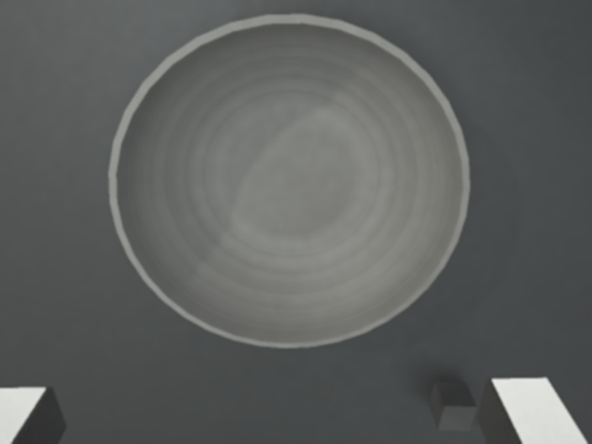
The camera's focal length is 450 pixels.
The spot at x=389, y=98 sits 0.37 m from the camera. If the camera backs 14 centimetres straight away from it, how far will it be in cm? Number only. 51
